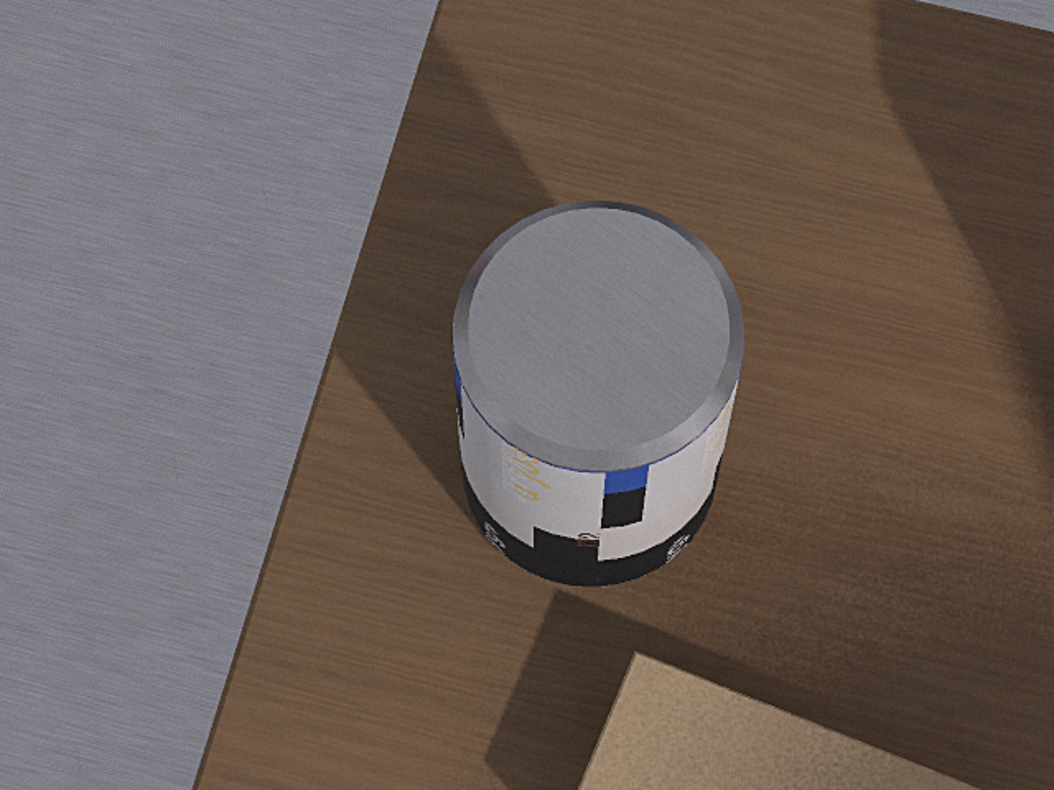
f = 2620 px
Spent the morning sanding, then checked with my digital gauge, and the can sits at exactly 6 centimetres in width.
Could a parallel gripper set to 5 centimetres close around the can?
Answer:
No.
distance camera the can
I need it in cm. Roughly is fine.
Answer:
Approximately 56 centimetres.
